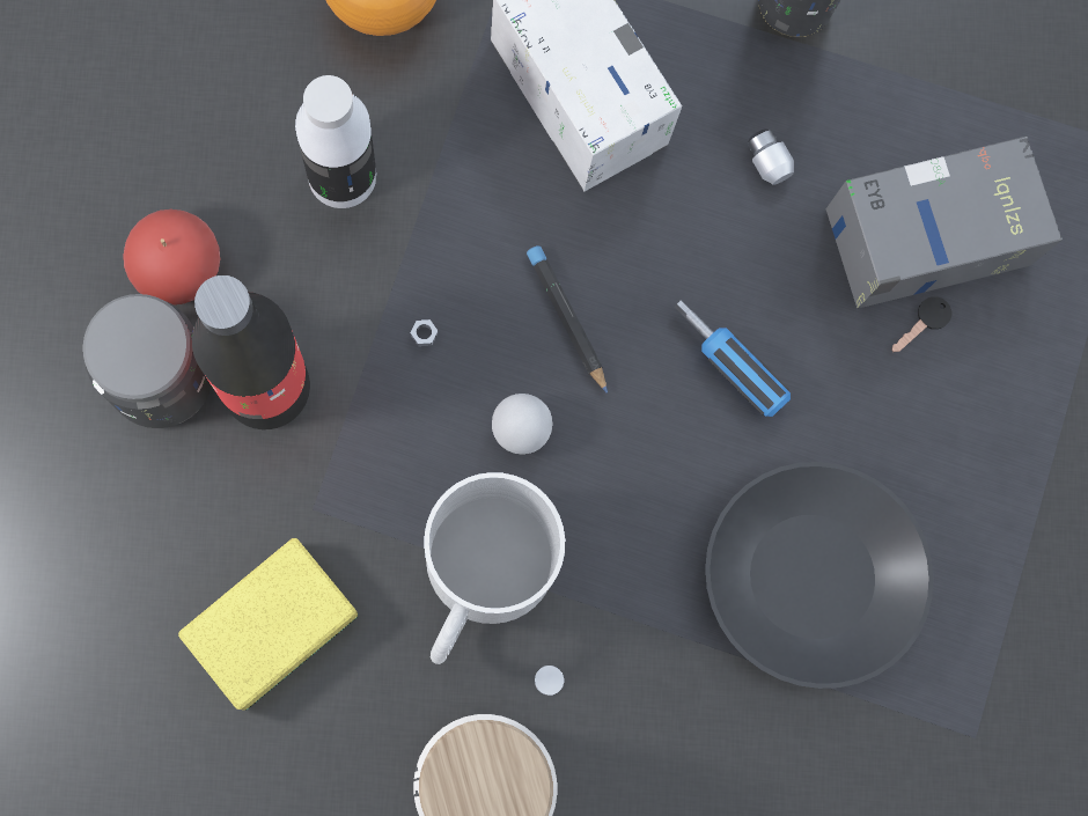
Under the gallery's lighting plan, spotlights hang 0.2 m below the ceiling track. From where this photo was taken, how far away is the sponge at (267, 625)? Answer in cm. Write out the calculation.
Real size: about 6.5 cm
Opposite edges: (235, 586), (300, 664)
Apparent size = sqrt((300 - 235)^2 + (664 - 586)^2) = 102 px
Focal length: about 1740 px
Distance = focal length * real size / apparent size = 1740 * 6.5 / 102 = 110.9 cm
